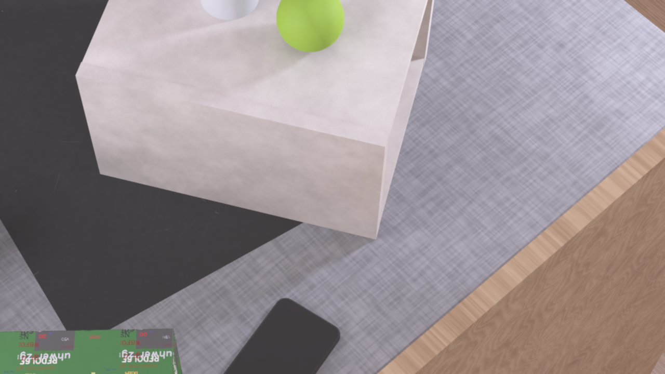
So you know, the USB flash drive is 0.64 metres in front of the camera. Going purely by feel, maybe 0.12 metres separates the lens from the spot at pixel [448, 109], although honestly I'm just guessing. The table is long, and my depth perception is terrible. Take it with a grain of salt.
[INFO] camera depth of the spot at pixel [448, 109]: 1.55 metres
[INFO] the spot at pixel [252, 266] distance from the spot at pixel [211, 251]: 0.05 metres
